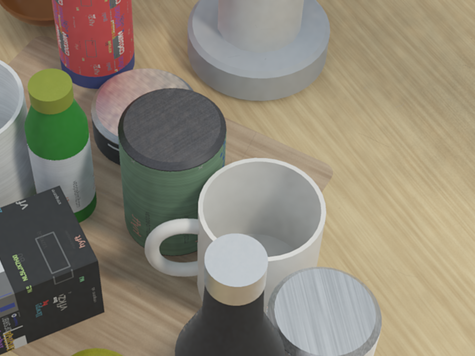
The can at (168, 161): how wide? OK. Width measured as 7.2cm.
7.2cm
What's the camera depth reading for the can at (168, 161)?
68cm
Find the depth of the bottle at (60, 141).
70.9cm
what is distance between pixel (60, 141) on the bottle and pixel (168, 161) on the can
8.1cm
